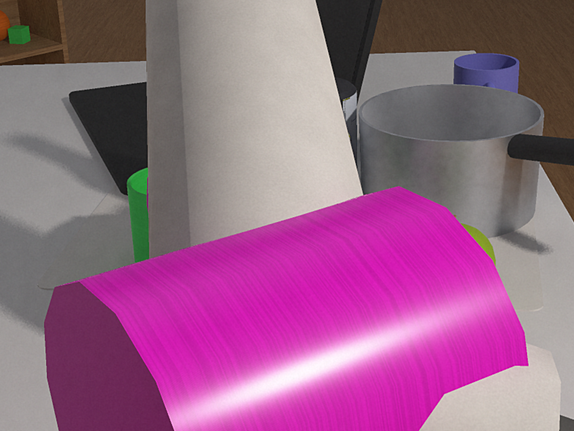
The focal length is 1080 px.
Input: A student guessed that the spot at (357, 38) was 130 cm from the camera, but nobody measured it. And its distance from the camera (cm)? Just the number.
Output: 113.4
